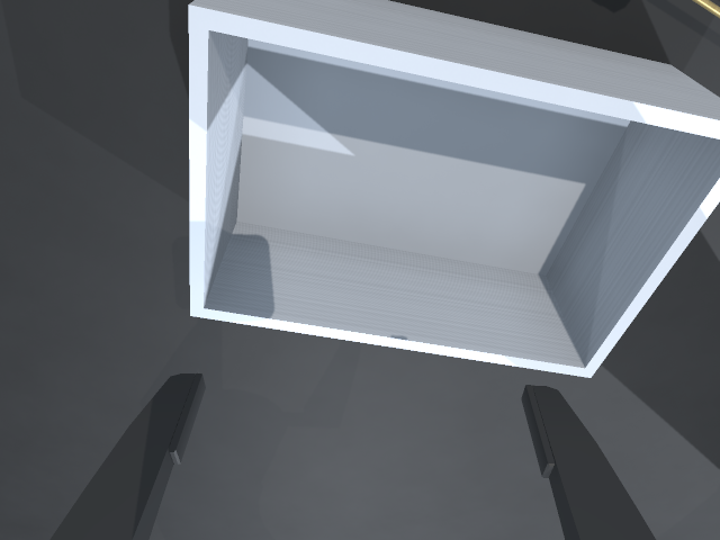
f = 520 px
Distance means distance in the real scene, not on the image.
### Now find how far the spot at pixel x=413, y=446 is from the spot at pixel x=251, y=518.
20.7 centimetres

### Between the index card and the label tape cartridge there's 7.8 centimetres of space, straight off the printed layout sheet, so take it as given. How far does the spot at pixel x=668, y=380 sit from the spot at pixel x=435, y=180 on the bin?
25.4 centimetres

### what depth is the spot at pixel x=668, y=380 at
38.9 centimetres

